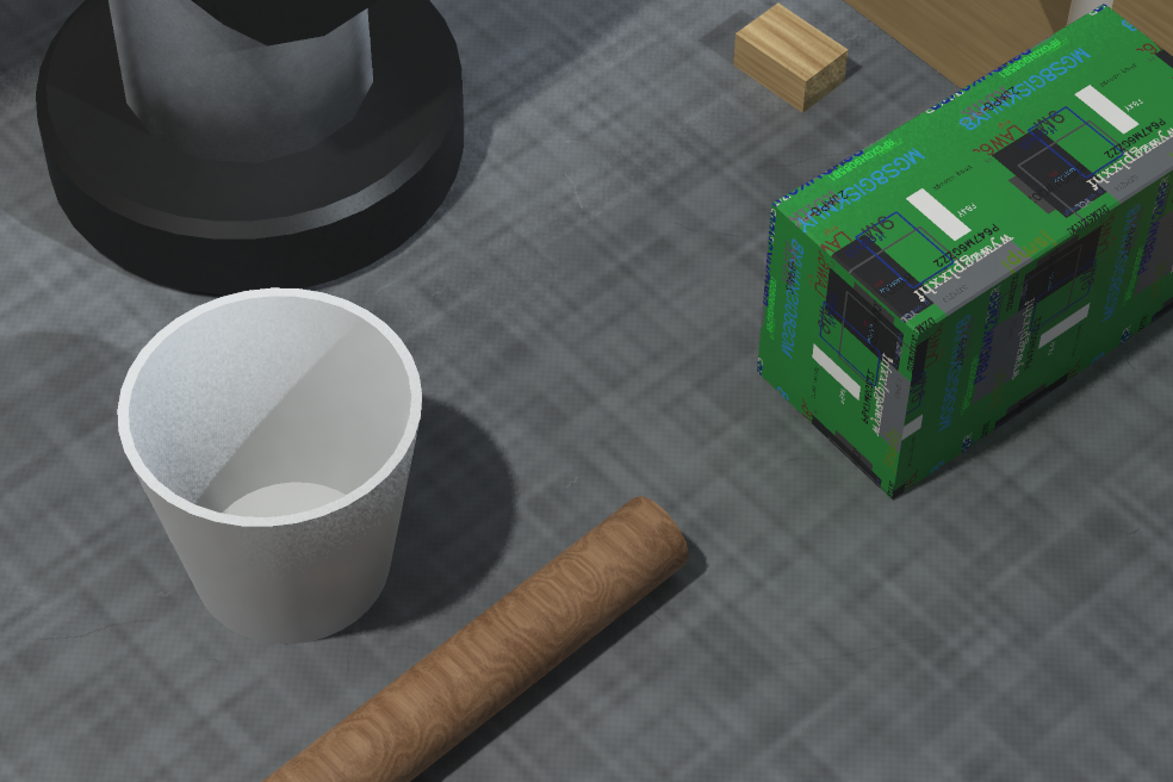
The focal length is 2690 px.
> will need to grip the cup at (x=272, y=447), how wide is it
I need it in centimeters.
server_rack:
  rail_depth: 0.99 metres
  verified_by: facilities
7.9 centimetres
